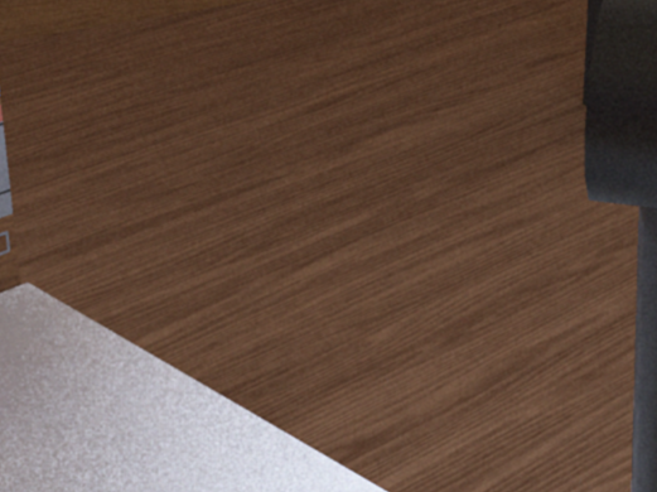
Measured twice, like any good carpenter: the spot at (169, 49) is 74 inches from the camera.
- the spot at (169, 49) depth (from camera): 74 inches.
